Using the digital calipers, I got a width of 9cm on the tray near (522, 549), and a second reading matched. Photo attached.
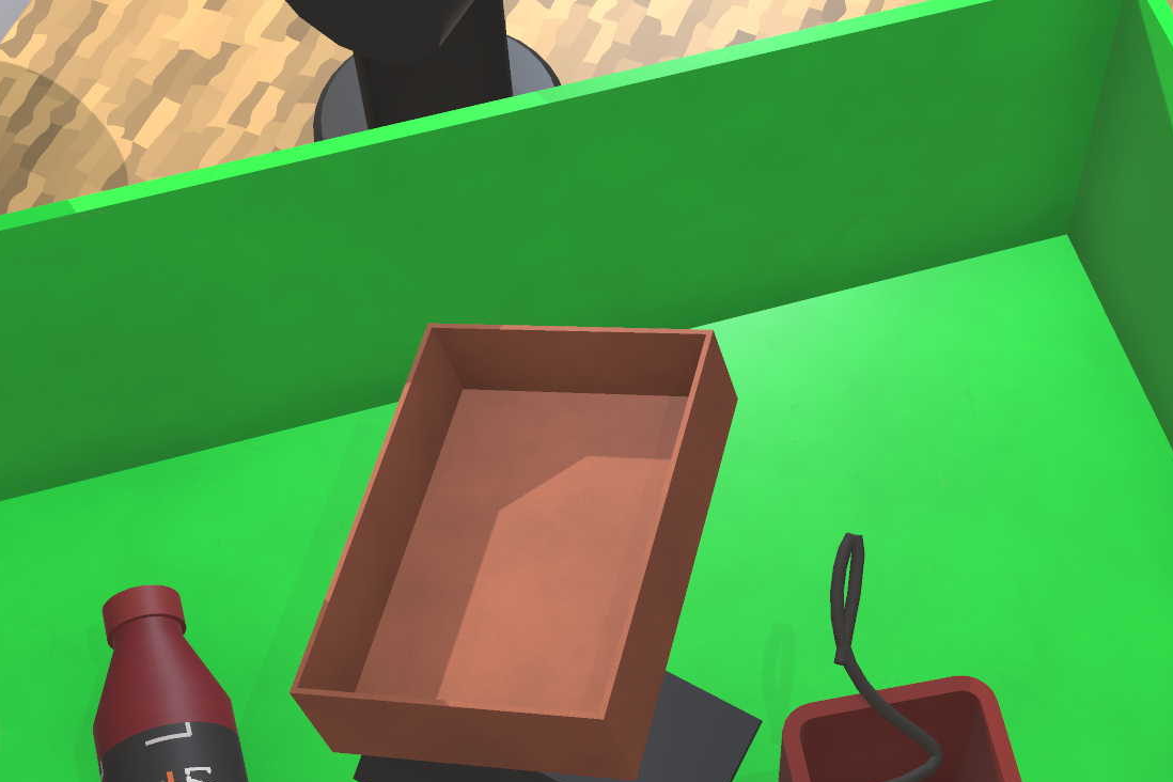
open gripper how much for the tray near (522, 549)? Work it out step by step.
Physical size = 9.0 cm, as given
No estimate is needed, so the answer is 9.0 cm.
